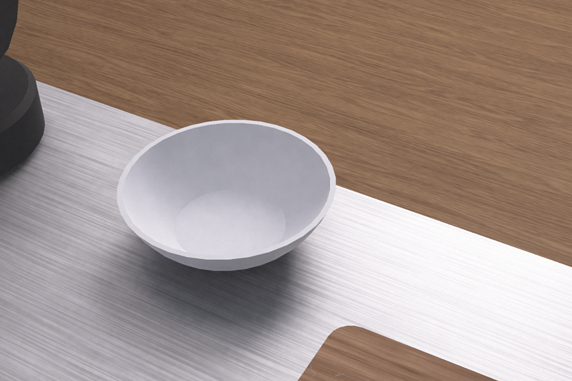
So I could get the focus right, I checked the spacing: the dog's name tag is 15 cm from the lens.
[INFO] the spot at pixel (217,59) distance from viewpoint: 195.4 cm
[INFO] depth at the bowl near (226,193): 53.1 cm
